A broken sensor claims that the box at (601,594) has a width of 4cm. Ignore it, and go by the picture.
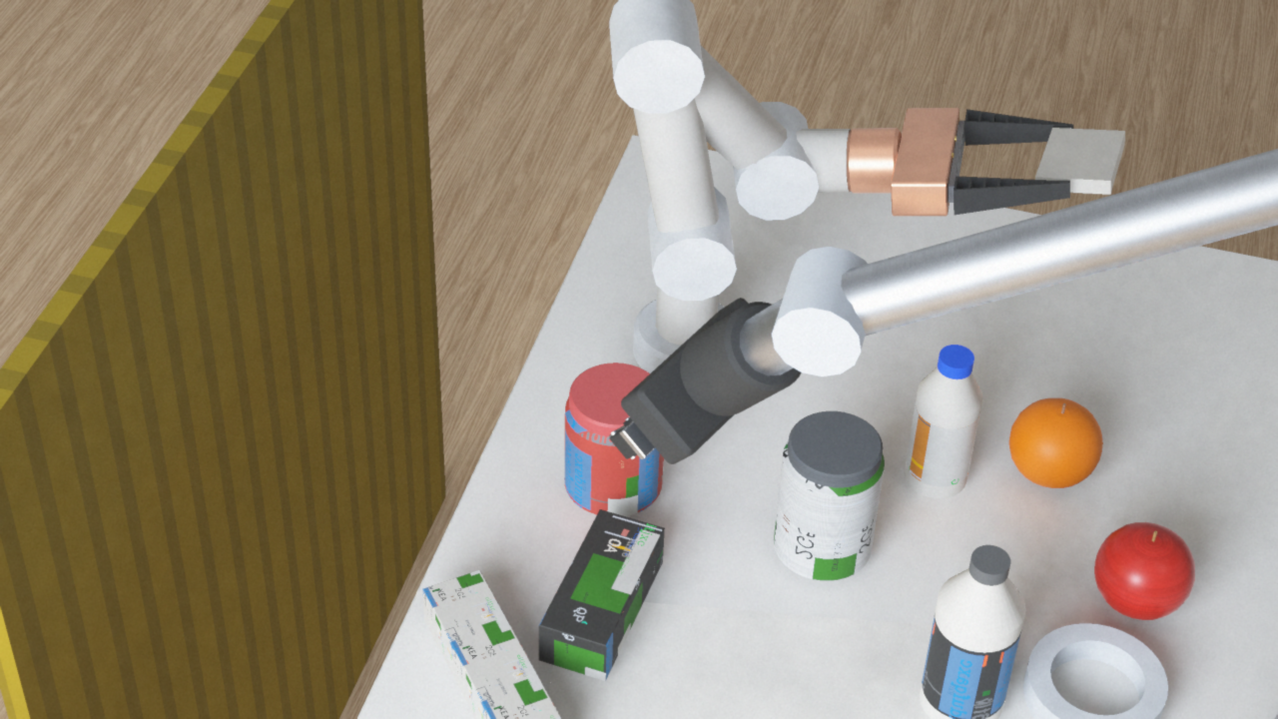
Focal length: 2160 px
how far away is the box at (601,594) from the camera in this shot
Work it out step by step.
Real size: about 6.7 cm
Edge pixels: (565, 576), (638, 612)
Size in pixels = sqrt((638 - 565)^2 + (612 - 576)^2) = 81 px
Depth = focal length * real size / size in pixels = 2160 * 6.7 / 81 = 178.7 cm
